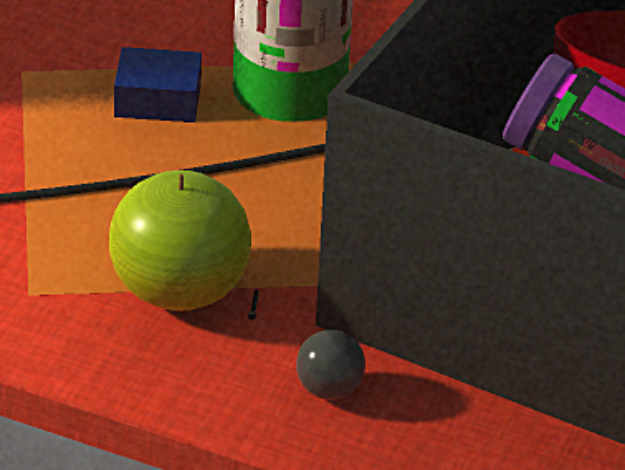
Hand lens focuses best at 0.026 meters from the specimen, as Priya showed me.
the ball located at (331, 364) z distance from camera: 1.59 meters.
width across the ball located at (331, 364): 0.04 meters.
